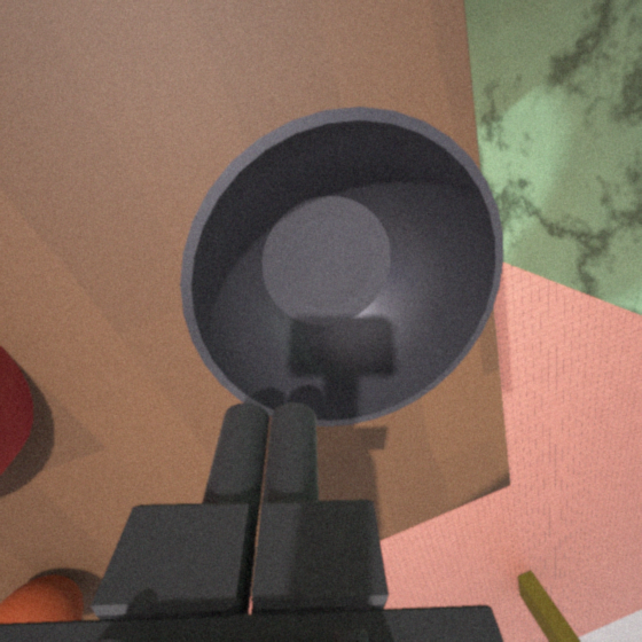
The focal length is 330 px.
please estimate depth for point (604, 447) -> It's 184.2 cm away.
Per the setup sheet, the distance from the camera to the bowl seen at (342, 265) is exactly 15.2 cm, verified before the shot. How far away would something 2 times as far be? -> It works out to 30.4 cm.
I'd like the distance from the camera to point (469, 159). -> The depth is 10.1 cm.
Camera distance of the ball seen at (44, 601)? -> 18 cm.
